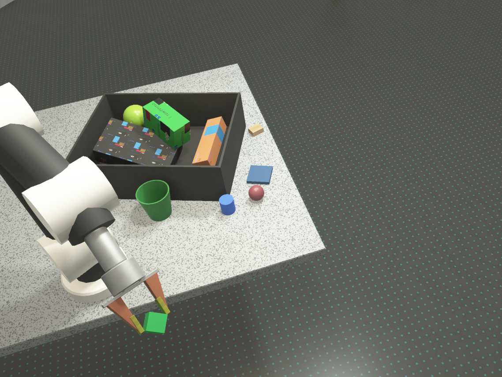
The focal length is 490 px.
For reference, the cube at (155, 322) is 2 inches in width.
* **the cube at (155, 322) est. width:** 2 inches
